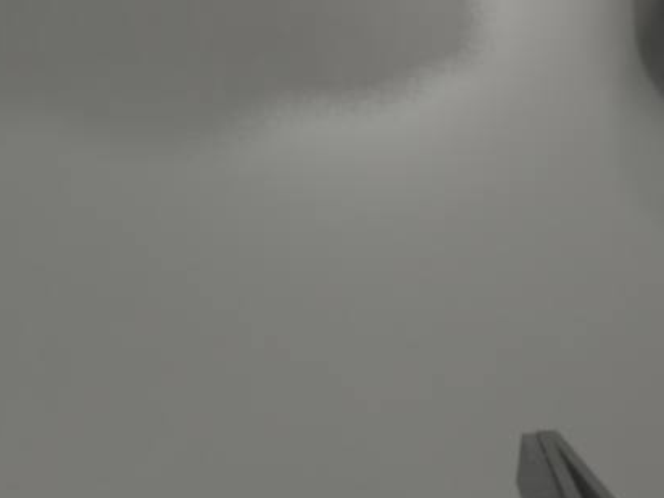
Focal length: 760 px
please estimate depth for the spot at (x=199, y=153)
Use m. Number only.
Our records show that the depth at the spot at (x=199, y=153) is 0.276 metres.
0.276
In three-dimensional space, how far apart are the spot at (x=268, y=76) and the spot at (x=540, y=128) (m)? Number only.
0.099
